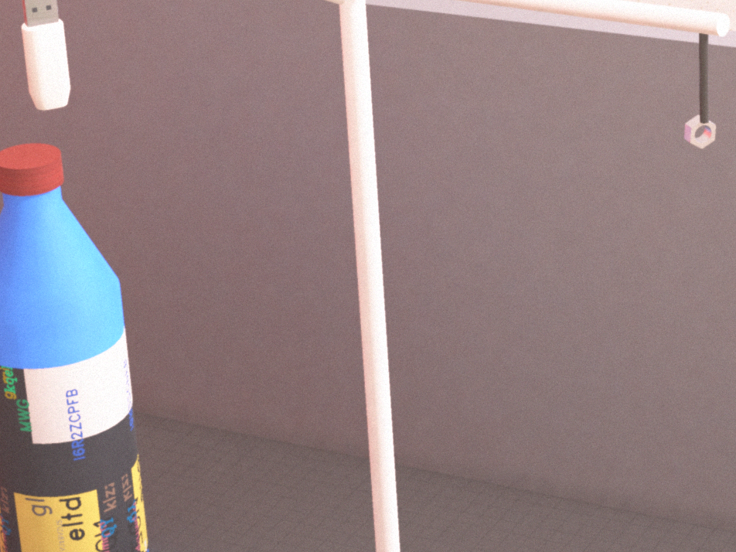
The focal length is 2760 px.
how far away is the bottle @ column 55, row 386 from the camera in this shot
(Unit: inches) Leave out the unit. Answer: 48.8
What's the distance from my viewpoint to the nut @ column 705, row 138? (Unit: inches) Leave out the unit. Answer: 38.2
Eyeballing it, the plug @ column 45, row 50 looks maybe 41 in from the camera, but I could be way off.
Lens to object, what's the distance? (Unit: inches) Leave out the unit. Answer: 39.8
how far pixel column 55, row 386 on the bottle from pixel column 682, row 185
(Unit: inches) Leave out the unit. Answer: 12
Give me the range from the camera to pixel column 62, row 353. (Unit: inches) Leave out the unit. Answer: 48.6
